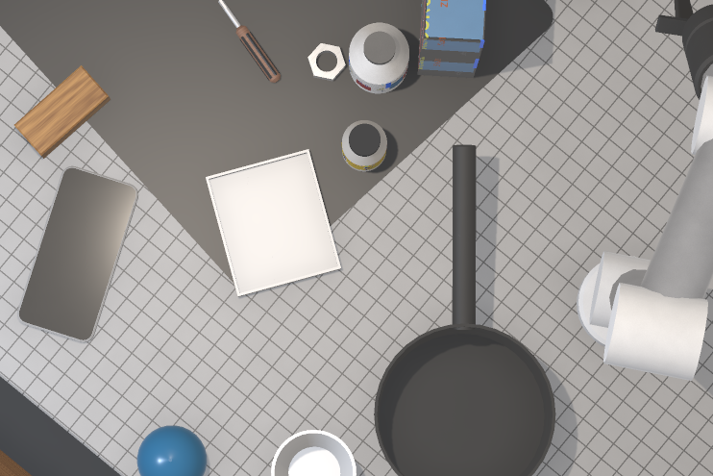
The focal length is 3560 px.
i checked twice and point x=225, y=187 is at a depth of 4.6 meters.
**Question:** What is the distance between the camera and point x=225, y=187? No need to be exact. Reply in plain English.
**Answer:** The depth is 4.6 meters.

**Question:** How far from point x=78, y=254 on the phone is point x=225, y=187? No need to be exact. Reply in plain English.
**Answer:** Straight line: 0.2 meters.

